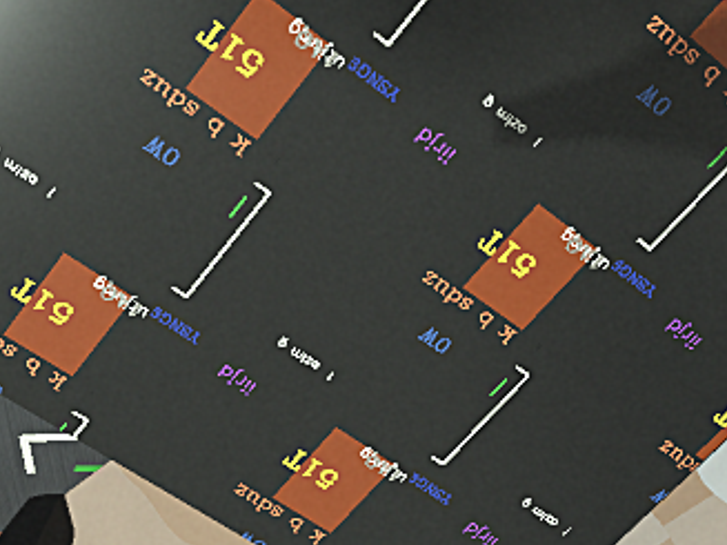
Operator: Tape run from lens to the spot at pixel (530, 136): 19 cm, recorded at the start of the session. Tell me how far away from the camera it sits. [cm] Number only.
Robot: 19
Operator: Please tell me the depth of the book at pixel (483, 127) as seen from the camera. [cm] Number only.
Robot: 19
